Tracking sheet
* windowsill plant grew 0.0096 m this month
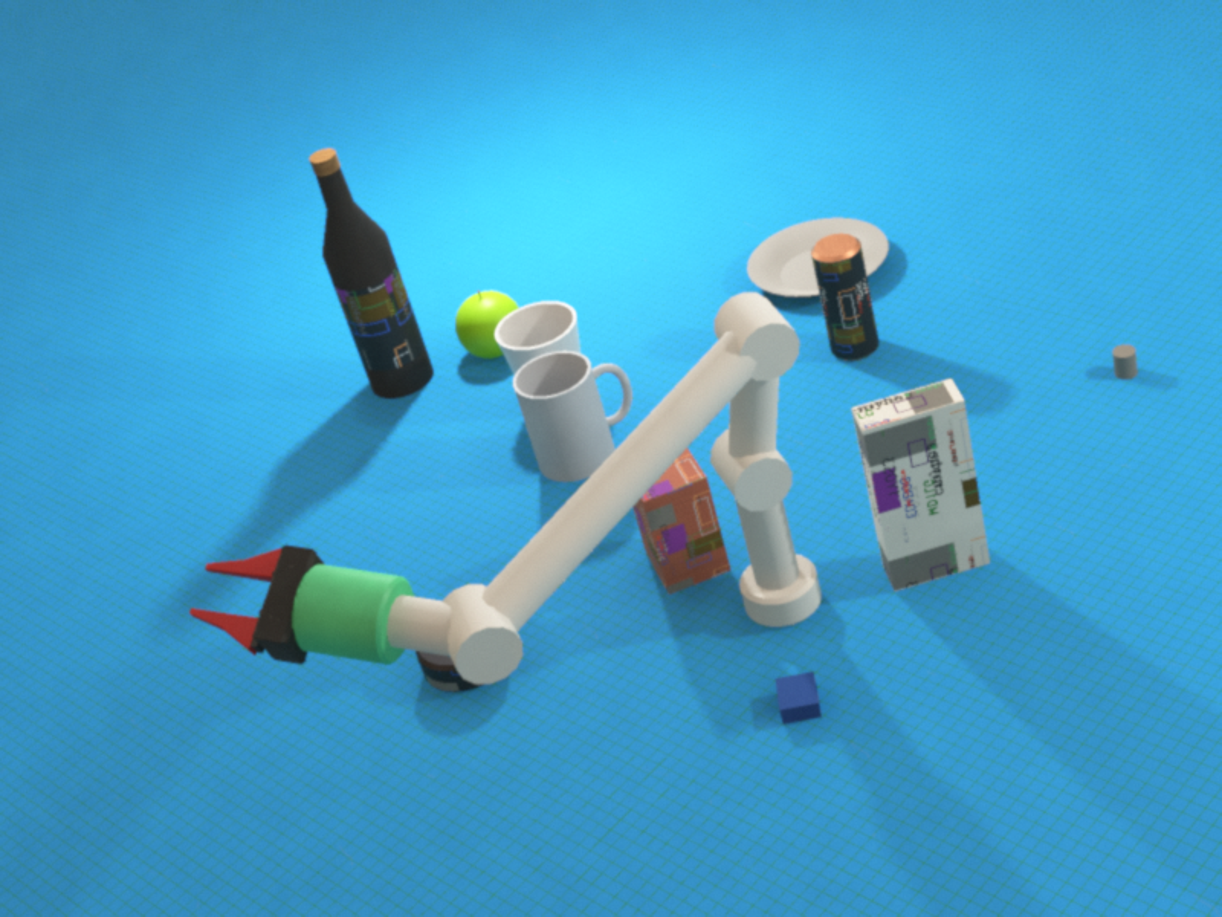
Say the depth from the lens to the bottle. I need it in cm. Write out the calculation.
True size ≈ 7.3 cm
Opposite edges: (333, 283), (395, 261)
Size in pixels = sqrt((395 - 333)^2 + (283 - 261)^2) = 66 px
Focal length ≈ 2000 px
Depth = focal length * true size / size in pixels = 2000 * 7.3 / 66 = 221.2 cm
